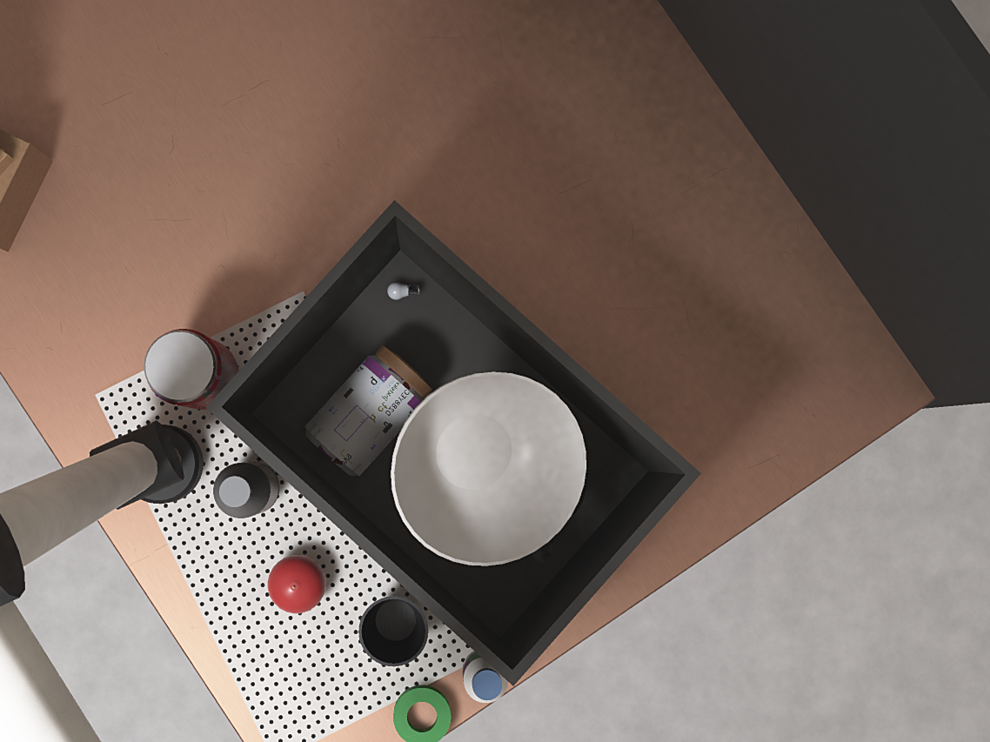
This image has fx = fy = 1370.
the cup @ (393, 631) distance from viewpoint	1.5 m
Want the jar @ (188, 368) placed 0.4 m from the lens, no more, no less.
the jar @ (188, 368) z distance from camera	1.3 m
